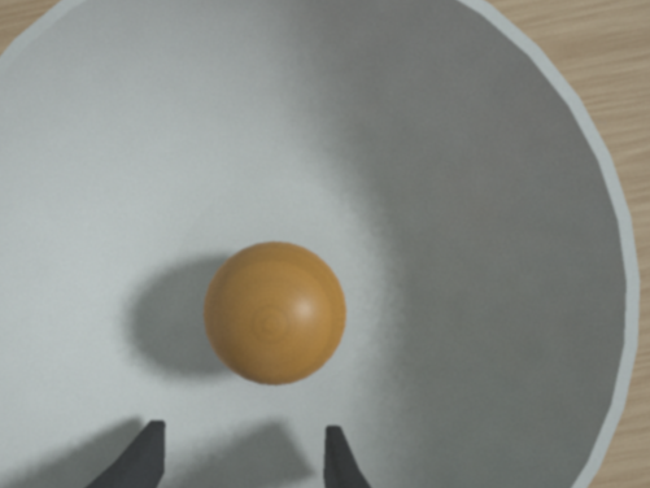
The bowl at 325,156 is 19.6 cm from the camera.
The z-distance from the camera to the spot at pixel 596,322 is 15.4 cm.
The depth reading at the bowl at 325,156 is 19.6 cm.
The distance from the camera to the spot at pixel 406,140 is 18.6 cm.
